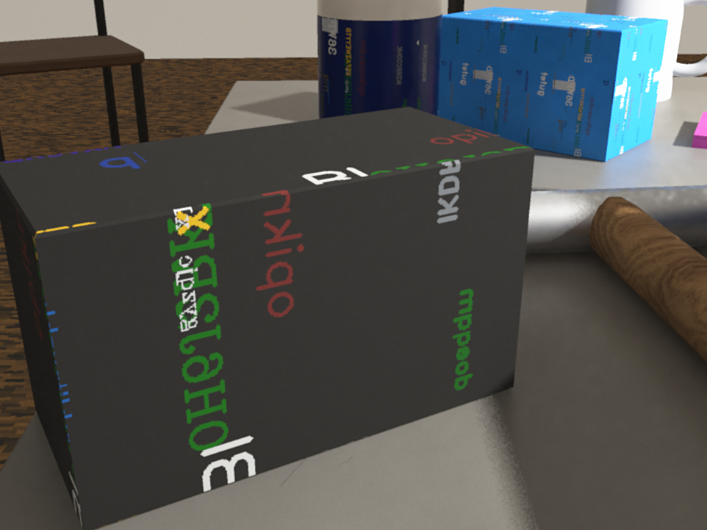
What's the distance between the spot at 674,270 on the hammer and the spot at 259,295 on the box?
Close to 15.7 cm.
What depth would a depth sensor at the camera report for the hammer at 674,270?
Around 28 cm.
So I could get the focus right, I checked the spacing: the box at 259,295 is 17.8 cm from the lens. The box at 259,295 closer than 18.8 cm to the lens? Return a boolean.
true
